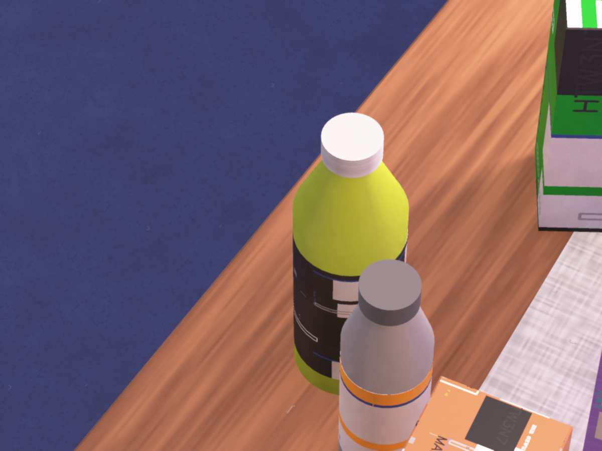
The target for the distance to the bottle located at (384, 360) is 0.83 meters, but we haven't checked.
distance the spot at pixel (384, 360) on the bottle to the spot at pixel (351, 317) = 0.03 meters.
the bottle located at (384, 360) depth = 1.03 meters.
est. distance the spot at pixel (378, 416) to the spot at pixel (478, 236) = 0.19 meters.
